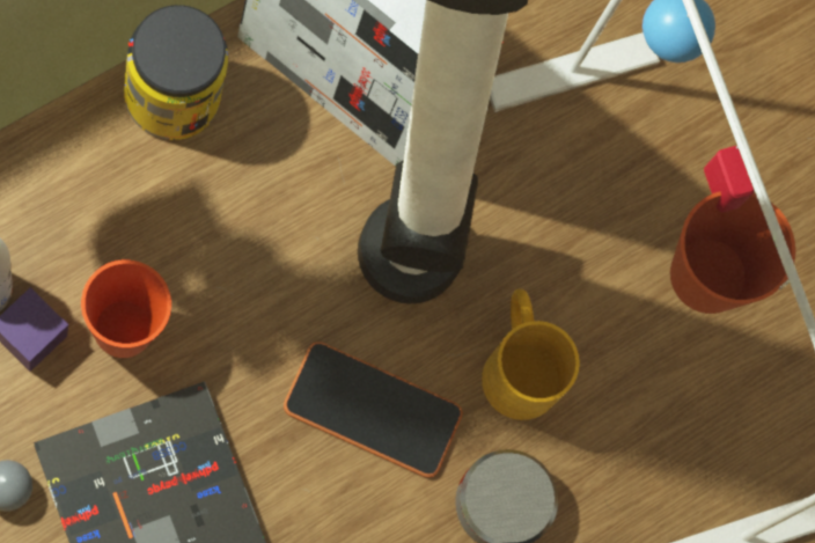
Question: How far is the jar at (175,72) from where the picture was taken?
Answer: Relative to the camera, the jar at (175,72) sits at a depth of 215 cm.

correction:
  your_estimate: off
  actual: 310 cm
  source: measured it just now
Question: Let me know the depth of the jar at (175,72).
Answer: The scene depth at the jar at (175,72) is 310 cm.

